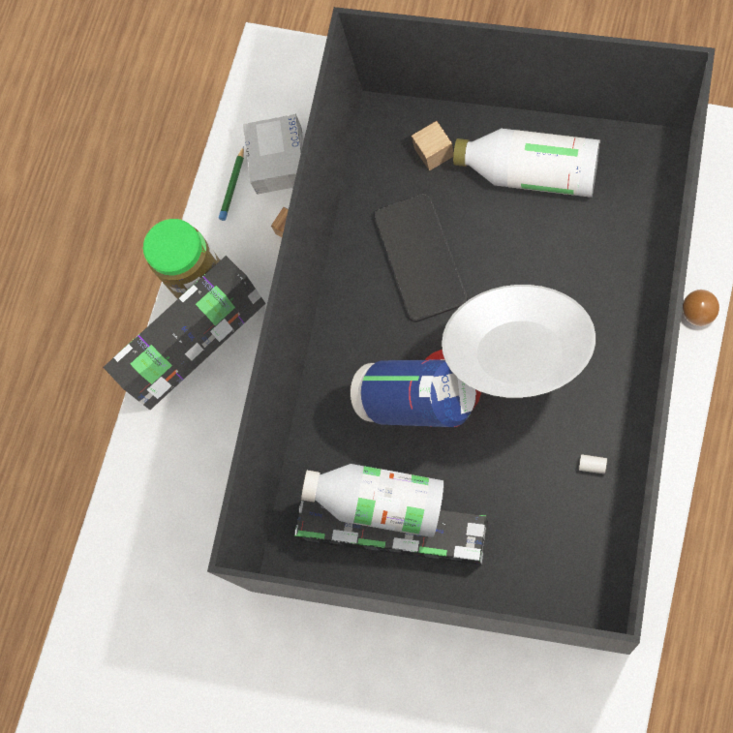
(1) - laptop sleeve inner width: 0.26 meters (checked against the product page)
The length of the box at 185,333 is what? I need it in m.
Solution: Looks like 0.17 meters.
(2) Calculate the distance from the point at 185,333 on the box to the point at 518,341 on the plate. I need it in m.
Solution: The distance is about 0.35 meters.
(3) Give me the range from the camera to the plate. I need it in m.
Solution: That's 1.24 meters.
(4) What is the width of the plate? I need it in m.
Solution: Roughly 0.15 meters.
